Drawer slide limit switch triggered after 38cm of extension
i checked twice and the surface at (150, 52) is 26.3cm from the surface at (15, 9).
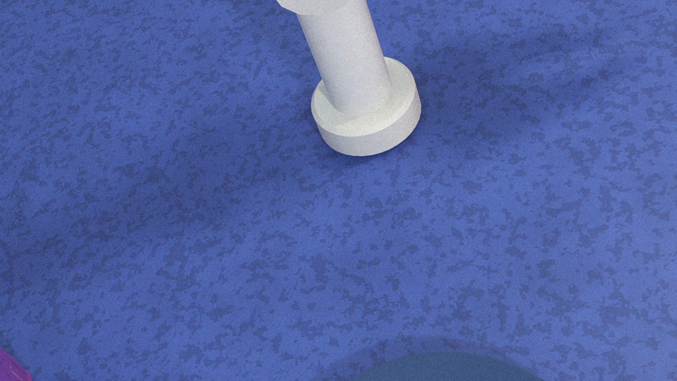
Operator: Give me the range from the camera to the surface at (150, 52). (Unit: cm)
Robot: 115.6cm.
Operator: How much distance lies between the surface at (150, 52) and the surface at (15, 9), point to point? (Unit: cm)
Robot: 26.3cm.
